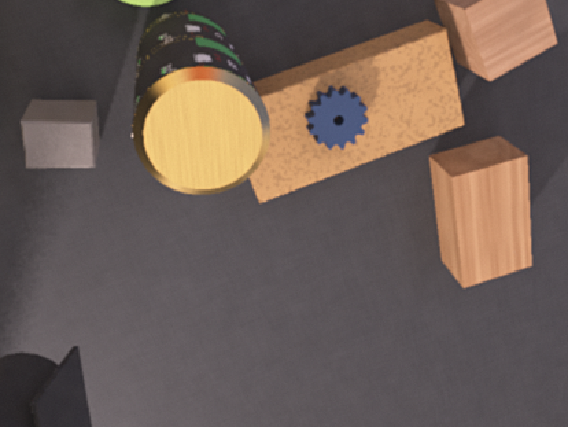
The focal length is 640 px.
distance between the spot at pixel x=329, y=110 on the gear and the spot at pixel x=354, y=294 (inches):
6
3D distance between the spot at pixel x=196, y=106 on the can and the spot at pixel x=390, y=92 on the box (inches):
6
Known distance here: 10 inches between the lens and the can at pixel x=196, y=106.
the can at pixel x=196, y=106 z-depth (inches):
10
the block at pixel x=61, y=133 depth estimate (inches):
14
